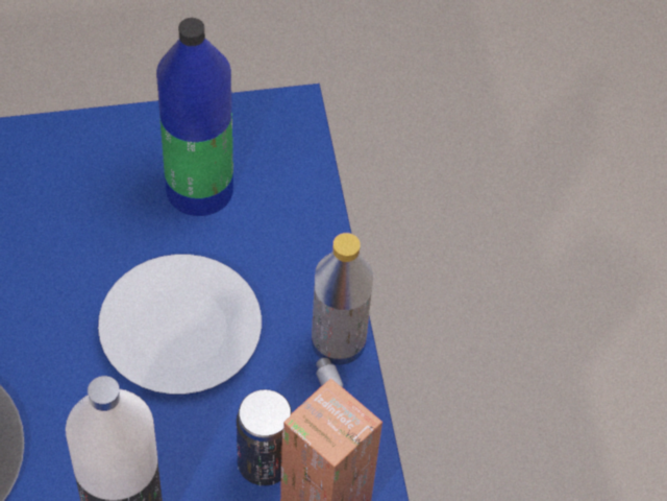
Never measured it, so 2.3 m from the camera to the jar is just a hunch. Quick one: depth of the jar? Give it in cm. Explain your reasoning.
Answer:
Real size ≈ 5.0 cm
Edge pixels: (237, 433), (281, 440)
Size in pixels = sqrt((281 - 237)^2 + (440 - 433)^2) = 45 px
Focal length ≈ 1580 px
Depth = focal length * real size / size in pixels = 1580 * 5.0 / 45 = 175.6 cm
